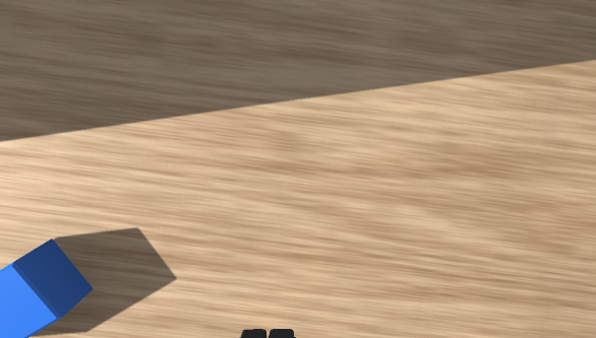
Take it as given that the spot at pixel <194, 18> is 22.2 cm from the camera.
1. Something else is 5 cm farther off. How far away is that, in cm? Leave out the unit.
27.2
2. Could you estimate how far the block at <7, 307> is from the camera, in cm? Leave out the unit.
22.7
